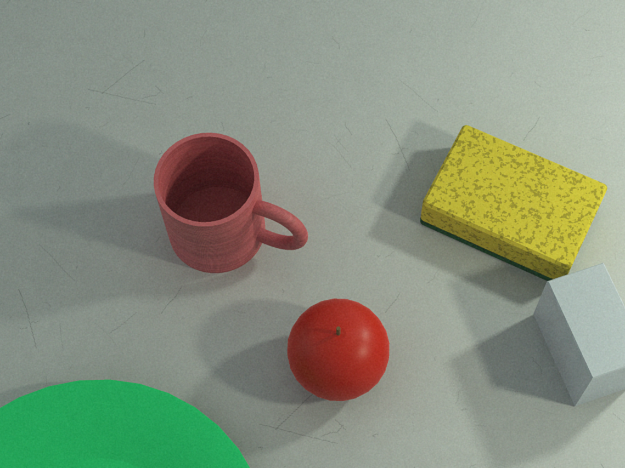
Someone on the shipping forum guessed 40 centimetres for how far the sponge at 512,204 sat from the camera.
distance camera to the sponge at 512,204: 83 centimetres
